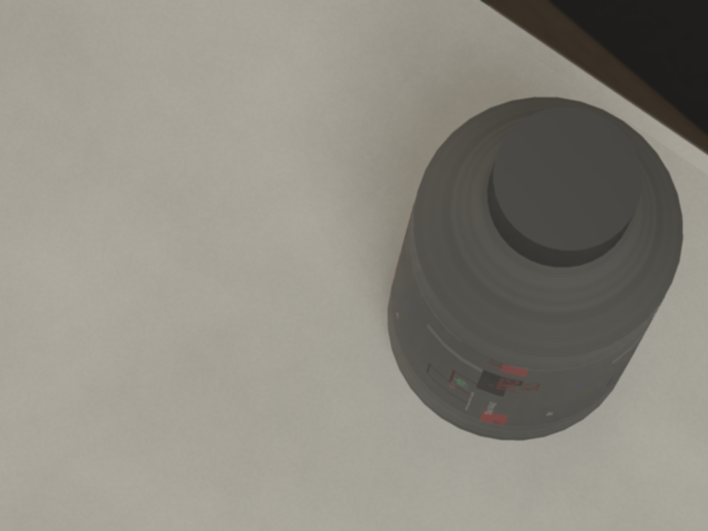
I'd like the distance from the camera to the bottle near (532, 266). 773 mm
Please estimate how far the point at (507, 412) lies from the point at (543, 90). 89 mm
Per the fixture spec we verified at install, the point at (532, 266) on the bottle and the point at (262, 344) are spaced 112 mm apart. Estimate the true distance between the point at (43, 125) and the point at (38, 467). 81 mm
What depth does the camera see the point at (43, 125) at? 881 mm
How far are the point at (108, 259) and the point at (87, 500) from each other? 56 mm
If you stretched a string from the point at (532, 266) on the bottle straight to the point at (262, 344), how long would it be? 112 mm
